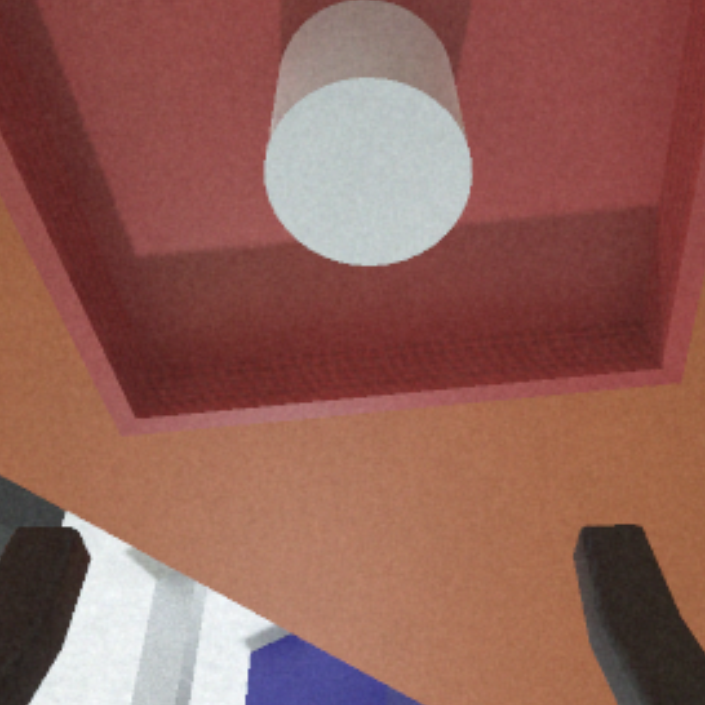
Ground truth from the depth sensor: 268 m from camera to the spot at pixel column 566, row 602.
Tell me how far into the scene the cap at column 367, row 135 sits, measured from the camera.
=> 118 mm
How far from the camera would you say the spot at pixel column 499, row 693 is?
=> 313 mm
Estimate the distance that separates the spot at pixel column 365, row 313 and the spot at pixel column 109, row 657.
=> 2248 mm
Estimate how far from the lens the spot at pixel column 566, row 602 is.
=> It looks closer to 268 mm, so I'd double-check that 268 m.
